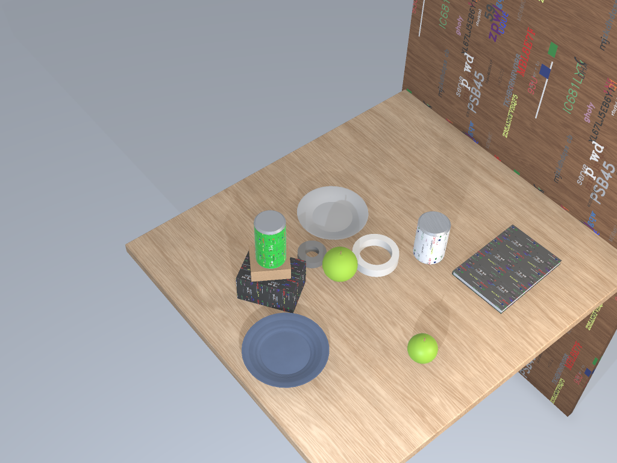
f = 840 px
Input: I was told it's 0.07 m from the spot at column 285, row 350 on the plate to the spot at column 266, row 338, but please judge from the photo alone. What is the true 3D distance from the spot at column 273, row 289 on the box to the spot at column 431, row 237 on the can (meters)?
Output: 0.37 m
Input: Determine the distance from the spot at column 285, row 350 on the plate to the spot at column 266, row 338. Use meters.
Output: 0.05 m
